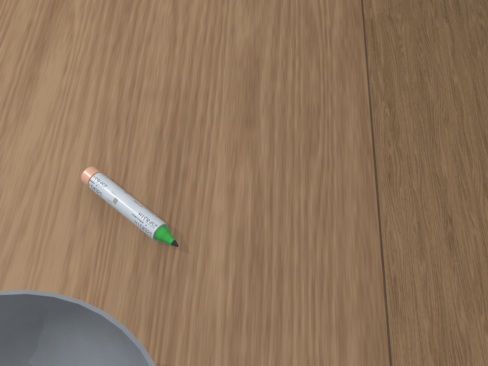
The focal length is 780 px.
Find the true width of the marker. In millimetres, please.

approximately 15 mm

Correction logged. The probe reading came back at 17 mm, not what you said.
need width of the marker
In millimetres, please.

17 mm

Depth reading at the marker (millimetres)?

approximately 667 mm

